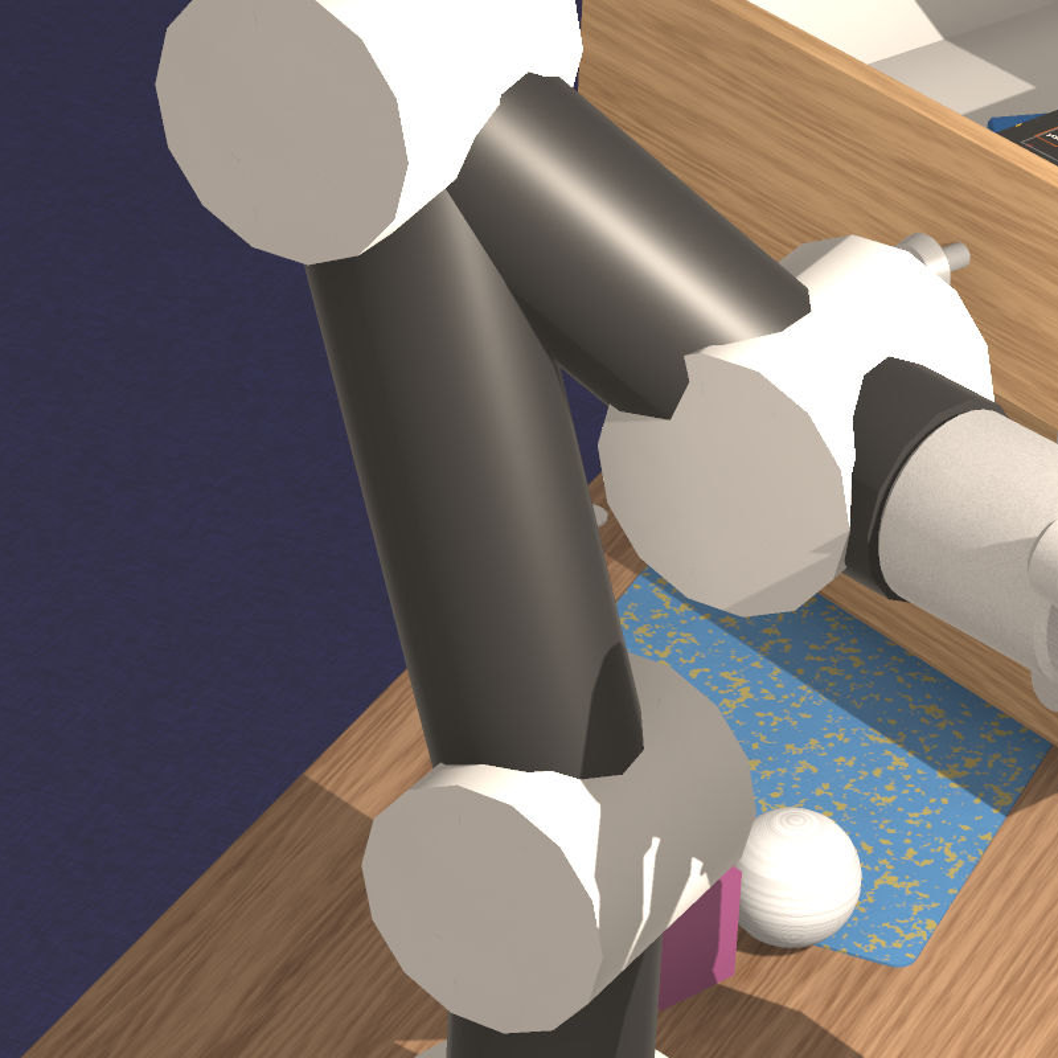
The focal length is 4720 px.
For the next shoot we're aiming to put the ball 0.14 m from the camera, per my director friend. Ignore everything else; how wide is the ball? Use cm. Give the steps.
Depth ≈ 189.2 cm
Edges: (742, 882), (861, 871)
Span in pixels = √((861 − 742)² + (882 − 871)²) = 120 px
Physical span = depth × span in pixels / focal length = 189.2 × 120 / 4720 = 4.8 cm
